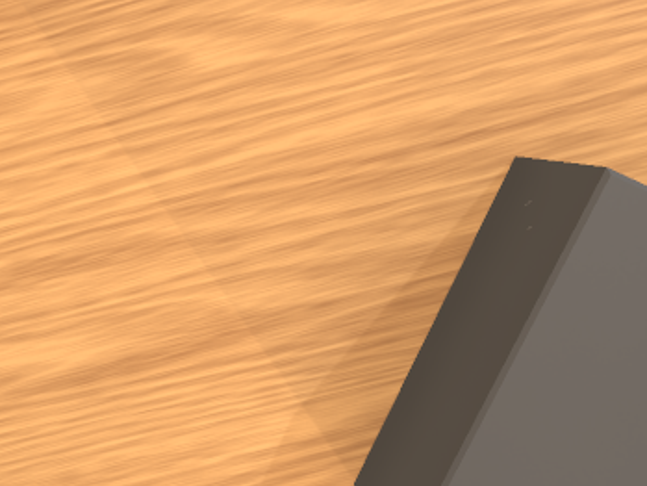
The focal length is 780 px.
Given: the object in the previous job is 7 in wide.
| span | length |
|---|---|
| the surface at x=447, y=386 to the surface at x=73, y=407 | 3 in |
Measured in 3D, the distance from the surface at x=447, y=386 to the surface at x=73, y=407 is 3 in.
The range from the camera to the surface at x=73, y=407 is 6 in.
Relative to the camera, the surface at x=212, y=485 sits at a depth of 6 in.
